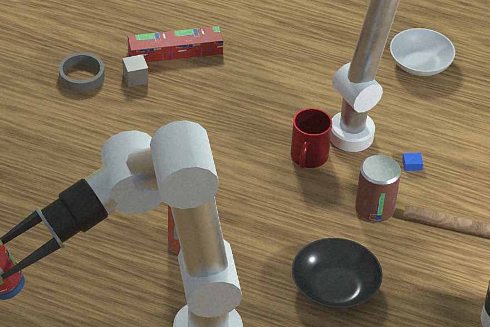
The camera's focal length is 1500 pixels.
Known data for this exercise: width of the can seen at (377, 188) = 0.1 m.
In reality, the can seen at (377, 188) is 0.1 m wide.
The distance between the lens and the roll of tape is 4.12 m.
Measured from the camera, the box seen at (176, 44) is 4.21 m away.
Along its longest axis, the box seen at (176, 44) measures 0.27 m.
